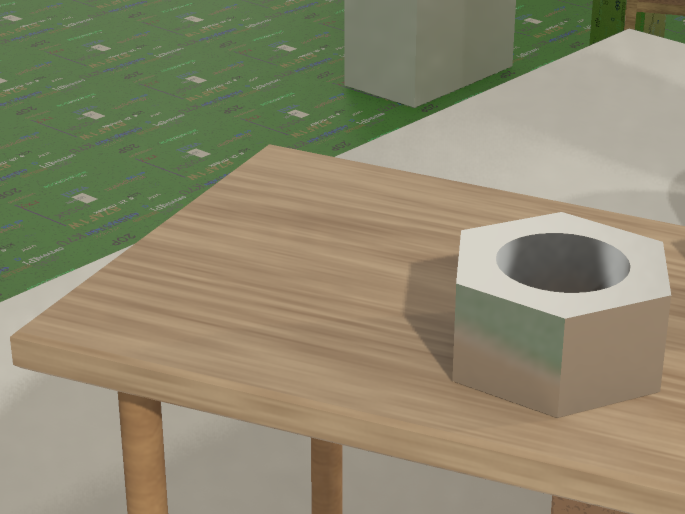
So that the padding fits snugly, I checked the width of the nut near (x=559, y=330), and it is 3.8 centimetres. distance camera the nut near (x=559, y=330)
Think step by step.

Actual span ≈ 3.8 cm, as given
Edge pixels: (455, 305), (667, 324)
Span in the image = √((667 − 455)² + (324 − 305)²) = 213 px
Focal length ≈ 1630 px
Depth = focal length × actual span / span in the image = 1630 × 3.8 / 213 = 29.1 cm
